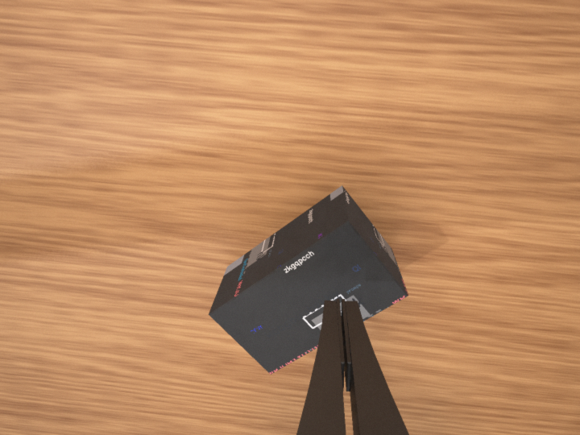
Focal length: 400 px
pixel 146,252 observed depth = 27.3 cm
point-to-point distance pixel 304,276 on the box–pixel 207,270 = 9.2 cm
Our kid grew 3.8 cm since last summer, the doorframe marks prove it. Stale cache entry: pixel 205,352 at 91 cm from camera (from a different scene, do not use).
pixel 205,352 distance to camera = 30.6 cm
